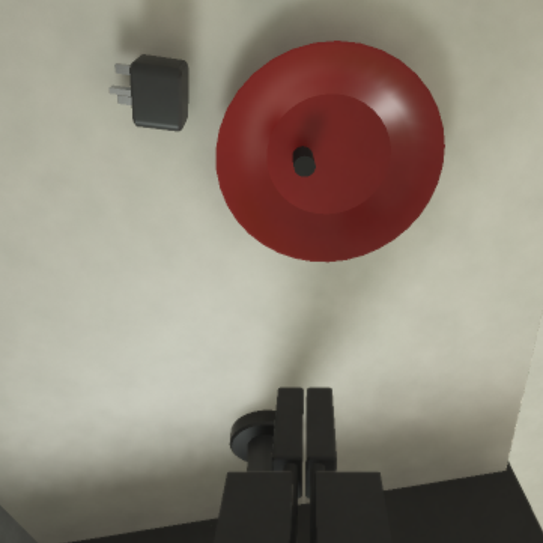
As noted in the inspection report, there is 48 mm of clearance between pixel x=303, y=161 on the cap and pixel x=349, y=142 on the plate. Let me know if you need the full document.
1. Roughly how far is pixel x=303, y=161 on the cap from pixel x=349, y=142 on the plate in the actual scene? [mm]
48 mm
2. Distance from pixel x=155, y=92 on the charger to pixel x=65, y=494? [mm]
Around 592 mm
